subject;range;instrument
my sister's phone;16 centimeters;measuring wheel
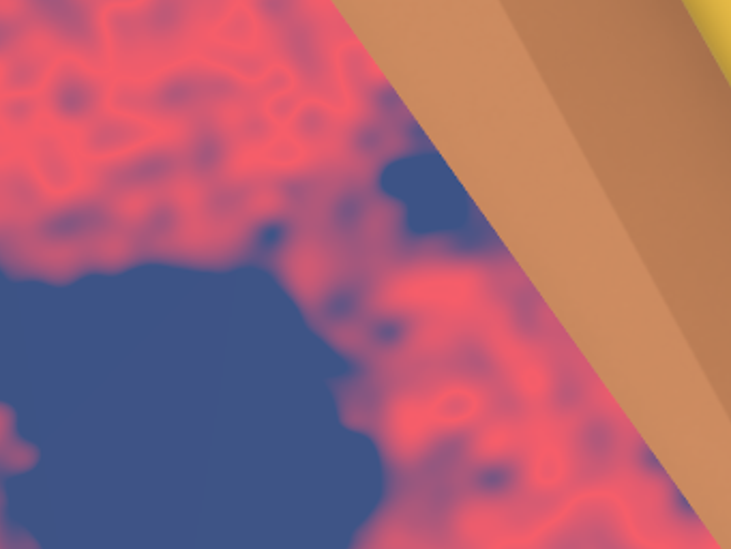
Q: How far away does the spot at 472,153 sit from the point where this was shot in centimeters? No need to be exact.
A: 50 centimeters
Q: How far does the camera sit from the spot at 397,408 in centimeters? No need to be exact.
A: 49 centimeters
